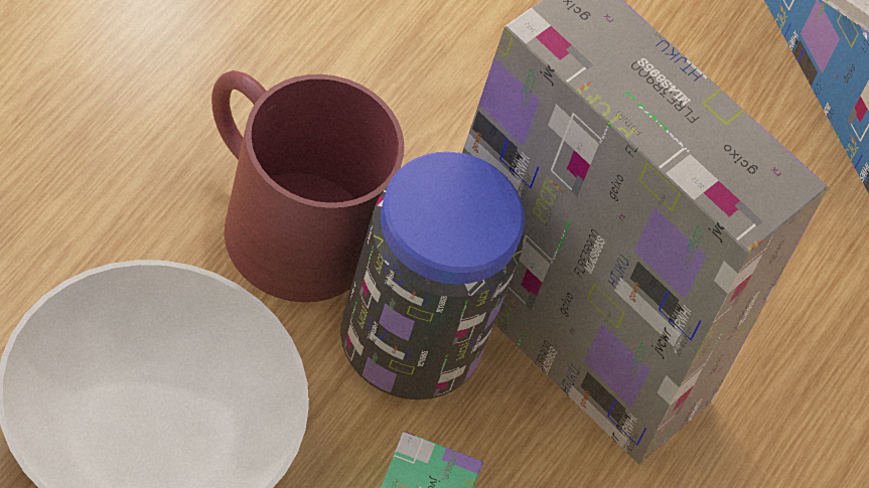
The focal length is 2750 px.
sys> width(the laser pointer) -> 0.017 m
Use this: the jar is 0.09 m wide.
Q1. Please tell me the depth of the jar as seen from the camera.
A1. 1.62 m from the camera.

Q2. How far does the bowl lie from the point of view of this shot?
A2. 1.7 m from the camera.

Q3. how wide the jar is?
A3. 0.09 m wide.

